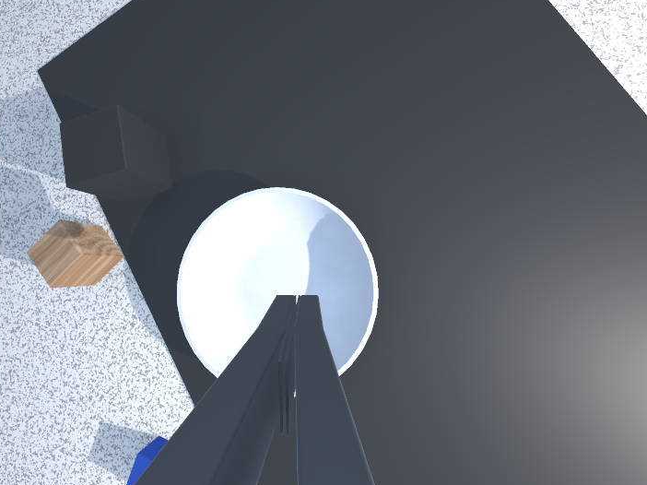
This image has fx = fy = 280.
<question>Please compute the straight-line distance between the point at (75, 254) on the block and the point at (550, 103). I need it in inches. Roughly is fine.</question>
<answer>Close to 14 in.</answer>
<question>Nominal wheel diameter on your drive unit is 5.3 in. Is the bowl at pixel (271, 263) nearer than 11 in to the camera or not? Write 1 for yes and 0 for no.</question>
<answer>1</answer>
